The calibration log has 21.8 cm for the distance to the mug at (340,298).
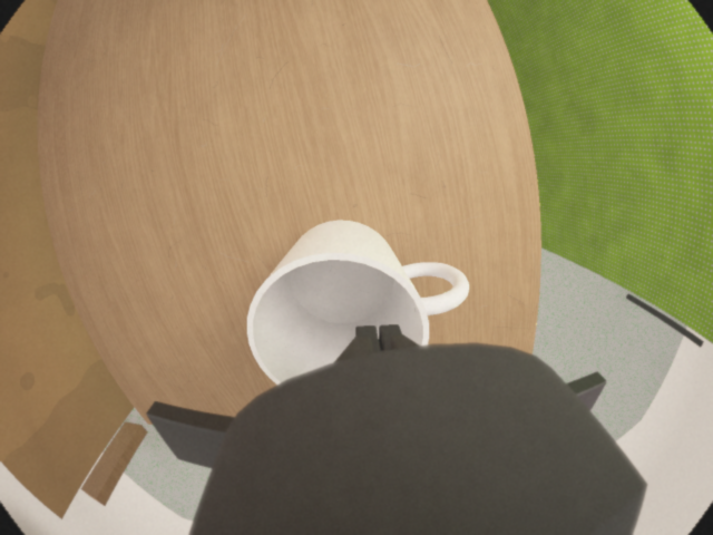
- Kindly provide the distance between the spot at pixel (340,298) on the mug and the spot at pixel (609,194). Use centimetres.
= 55.5
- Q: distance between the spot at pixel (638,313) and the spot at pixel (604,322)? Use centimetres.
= 63
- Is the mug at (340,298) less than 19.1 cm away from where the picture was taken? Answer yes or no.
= no
